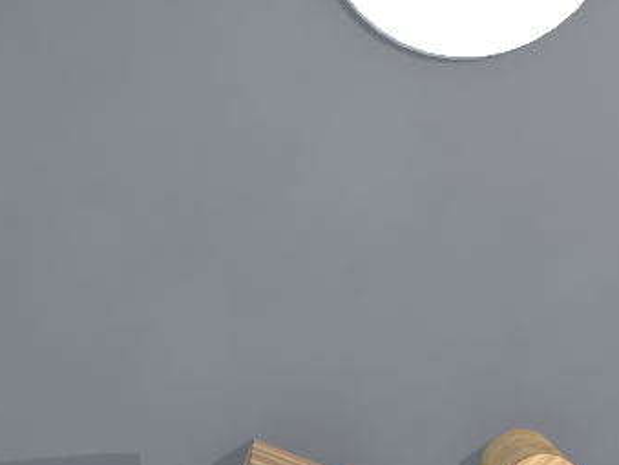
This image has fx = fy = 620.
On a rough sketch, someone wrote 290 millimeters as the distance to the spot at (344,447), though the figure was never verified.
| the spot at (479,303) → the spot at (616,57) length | 88 millimeters |
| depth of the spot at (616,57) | 200 millimeters |
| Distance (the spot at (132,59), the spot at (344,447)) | 144 millimeters |
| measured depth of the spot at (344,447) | 207 millimeters |
